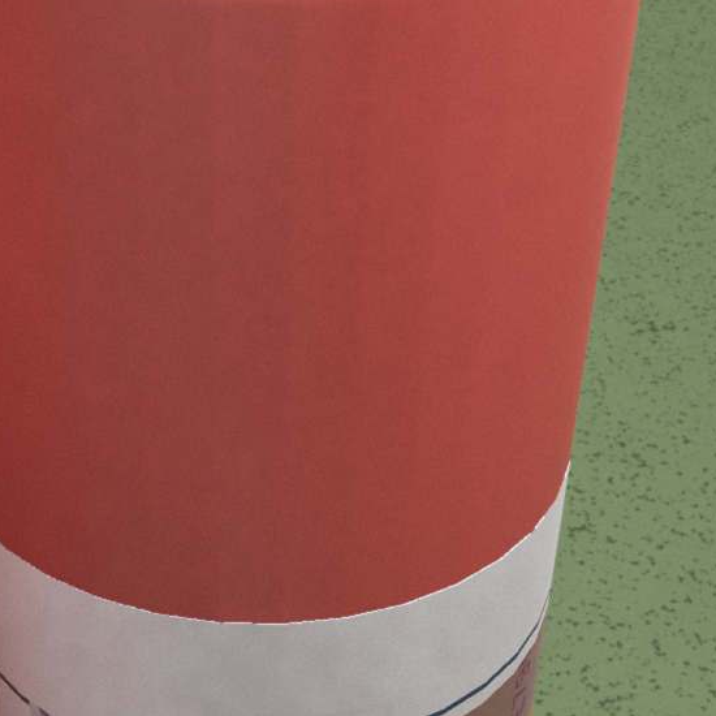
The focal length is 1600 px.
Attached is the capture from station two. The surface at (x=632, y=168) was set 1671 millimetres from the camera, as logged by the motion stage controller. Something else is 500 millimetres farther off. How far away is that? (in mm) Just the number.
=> 2171
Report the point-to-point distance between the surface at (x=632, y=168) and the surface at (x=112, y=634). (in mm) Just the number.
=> 1571
